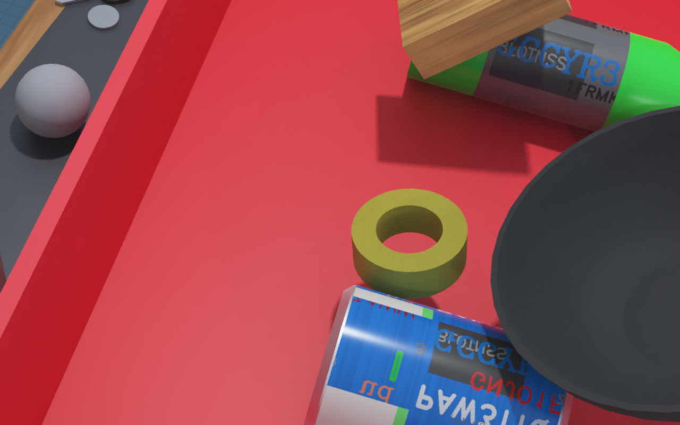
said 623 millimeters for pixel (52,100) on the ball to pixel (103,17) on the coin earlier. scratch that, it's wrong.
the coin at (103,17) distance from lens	677 millimeters
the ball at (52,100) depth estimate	597 millimeters
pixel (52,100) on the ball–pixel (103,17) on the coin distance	99 millimeters
